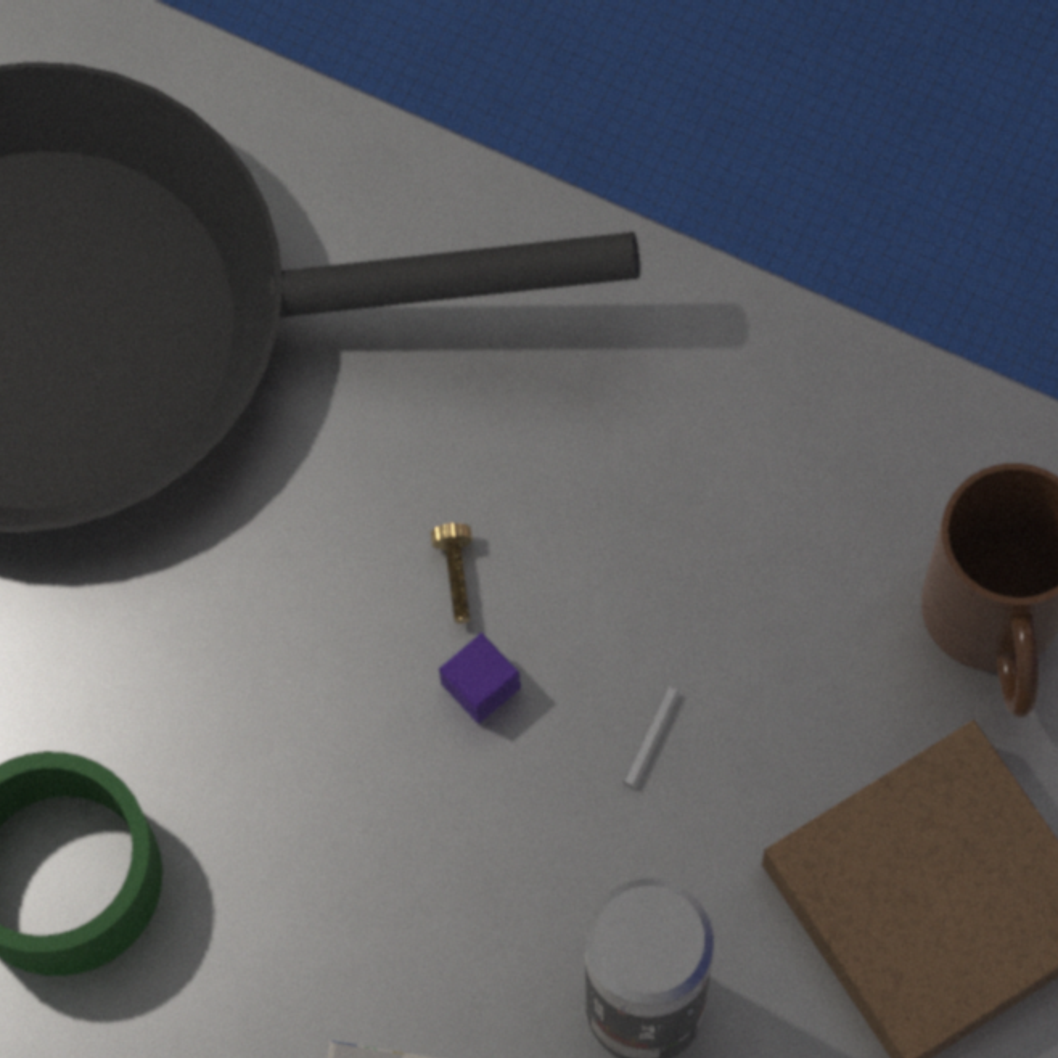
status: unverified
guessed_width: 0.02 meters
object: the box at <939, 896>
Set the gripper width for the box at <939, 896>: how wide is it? Around 0.12 meters.
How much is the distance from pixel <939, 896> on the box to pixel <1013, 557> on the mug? Around 0.18 meters.
